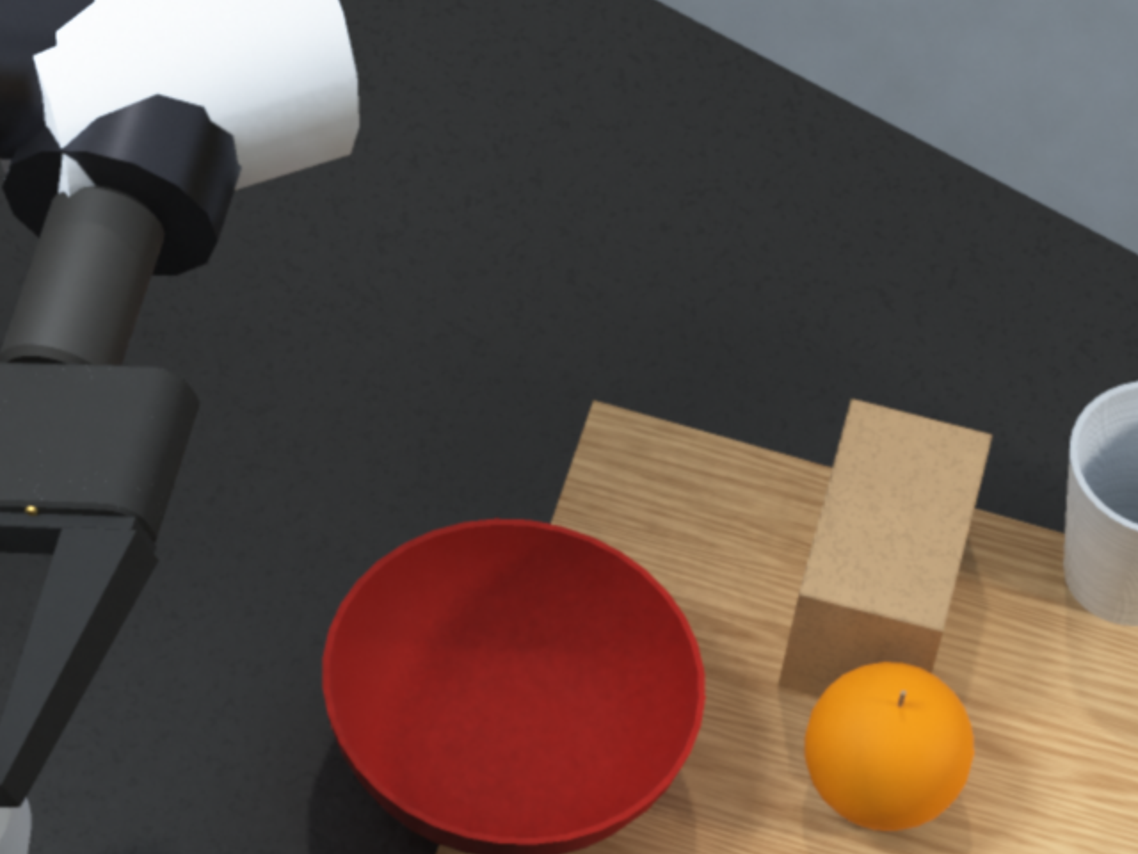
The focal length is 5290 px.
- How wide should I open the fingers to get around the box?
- ~0.06 m
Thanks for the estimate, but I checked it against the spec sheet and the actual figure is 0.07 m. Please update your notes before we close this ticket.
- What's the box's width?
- 0.07 m
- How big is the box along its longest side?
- ~0.13 m
